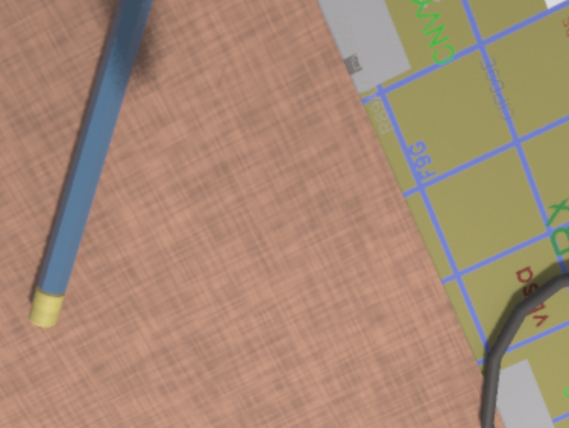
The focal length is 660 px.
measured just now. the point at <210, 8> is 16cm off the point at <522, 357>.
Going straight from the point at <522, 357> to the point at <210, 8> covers 16cm.
